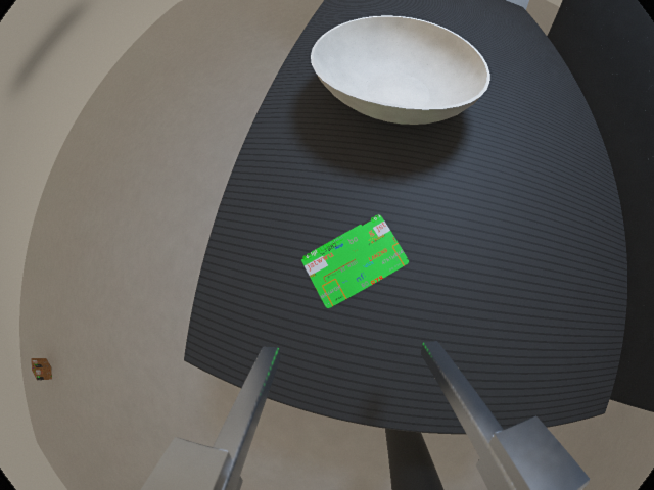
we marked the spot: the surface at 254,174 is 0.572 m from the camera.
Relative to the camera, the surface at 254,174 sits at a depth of 0.572 m.
